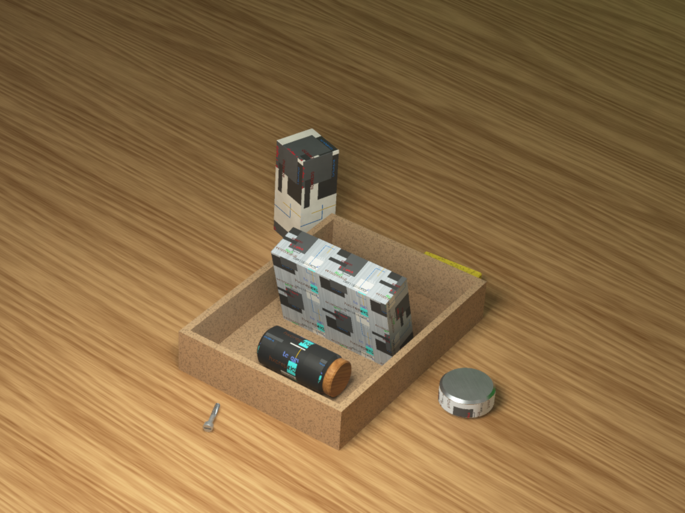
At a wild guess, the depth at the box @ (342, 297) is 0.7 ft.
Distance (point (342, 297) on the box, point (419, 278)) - 0.8 ft
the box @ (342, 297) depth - 9.6 ft
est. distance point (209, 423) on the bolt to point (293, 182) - 1.6 ft
